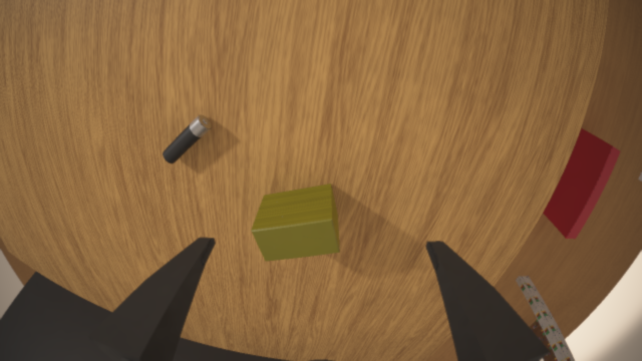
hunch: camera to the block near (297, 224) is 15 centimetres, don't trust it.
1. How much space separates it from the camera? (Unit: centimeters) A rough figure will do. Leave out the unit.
18
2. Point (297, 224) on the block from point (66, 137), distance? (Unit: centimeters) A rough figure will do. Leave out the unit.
28
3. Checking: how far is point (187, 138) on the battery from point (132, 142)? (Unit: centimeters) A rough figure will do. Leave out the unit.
7
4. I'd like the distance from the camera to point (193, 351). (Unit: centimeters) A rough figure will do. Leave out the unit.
46
